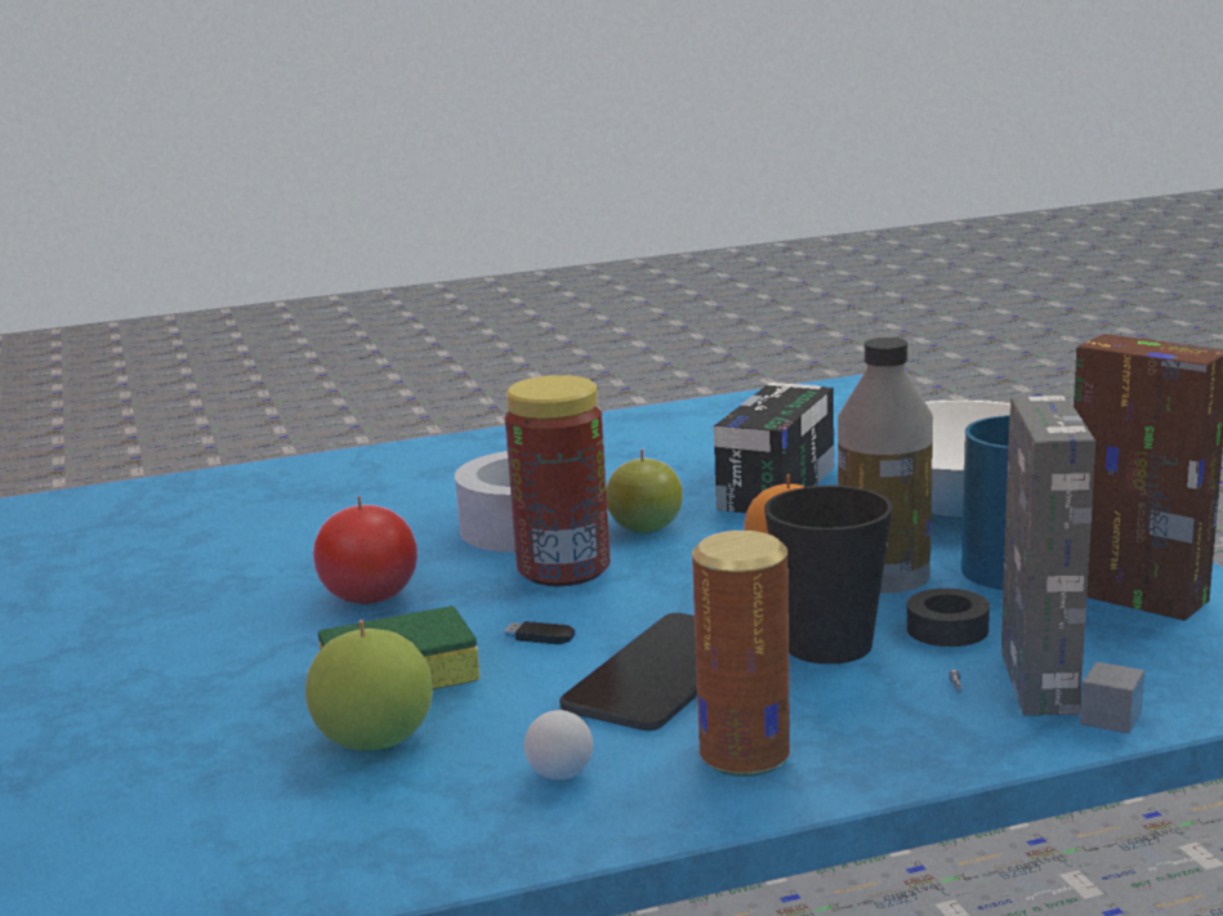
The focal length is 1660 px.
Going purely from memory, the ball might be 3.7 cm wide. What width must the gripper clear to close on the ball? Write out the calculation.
Depth: about 94.4 cm
Endpoints: (525, 745), (592, 745)
Size in the image = 592 - 525 = 67 px
Physical size = depth * size in the image / focal length = 94.4 * 67 / 1660 = 3.8 cm
